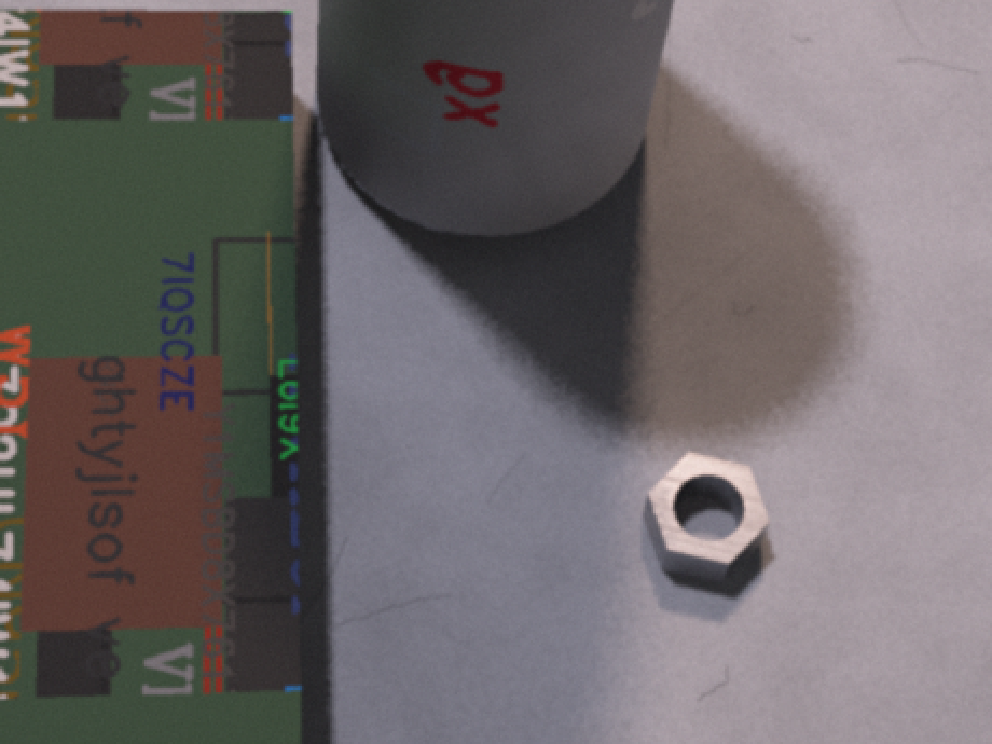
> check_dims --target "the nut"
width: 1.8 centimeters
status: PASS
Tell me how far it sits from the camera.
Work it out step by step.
Actual size = 1.8 cm, as given
Edge pixels: (645, 503), (764, 532)
Apparent size = sqrt((764 - 645)^2 + (532 - 503)^2) = 122 px
Focal length ≈ 3020 px
Distance from the camera = focal length * actual size / apparent size = 3020 * 1.8 / 122 = 44.6 cm
